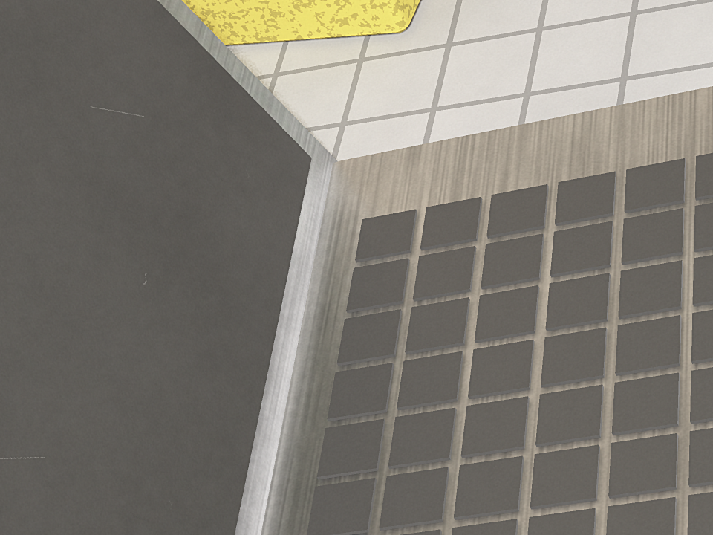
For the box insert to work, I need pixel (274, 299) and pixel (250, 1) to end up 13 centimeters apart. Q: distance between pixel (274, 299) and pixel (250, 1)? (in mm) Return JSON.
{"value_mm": 147}
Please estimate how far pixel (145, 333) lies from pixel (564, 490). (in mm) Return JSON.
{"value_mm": 108}
